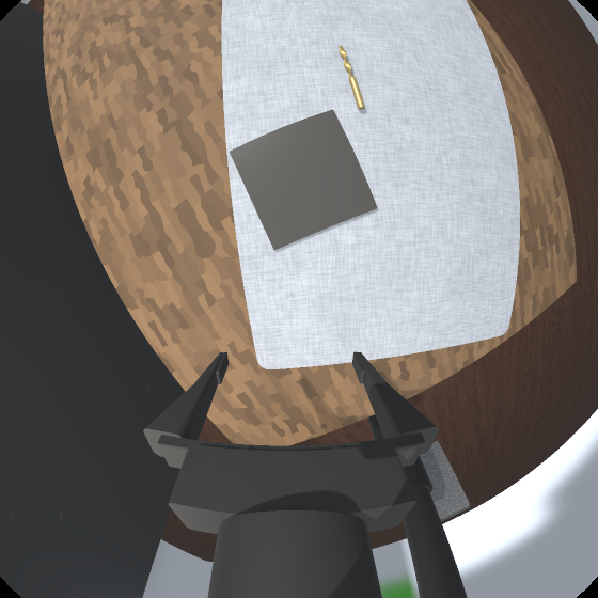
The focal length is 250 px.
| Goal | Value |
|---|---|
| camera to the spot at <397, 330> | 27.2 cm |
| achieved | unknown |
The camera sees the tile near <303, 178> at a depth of 22 cm.
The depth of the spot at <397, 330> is 27.3 cm.
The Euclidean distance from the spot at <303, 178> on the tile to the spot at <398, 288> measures 14.9 cm.
